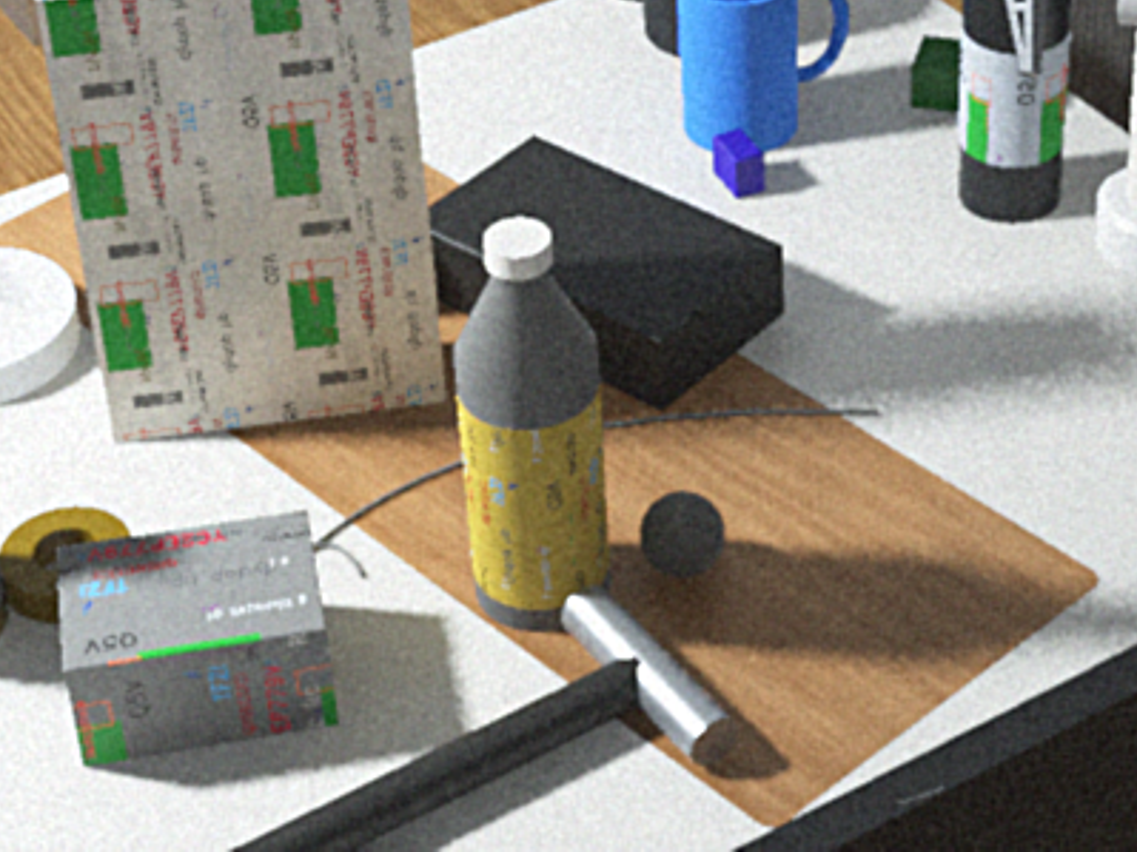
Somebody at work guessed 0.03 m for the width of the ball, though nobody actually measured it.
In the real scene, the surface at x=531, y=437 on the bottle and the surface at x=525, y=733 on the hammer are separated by 0.13 m, point to point.
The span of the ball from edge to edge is 0.04 m.
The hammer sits 1.4 m from the camera.
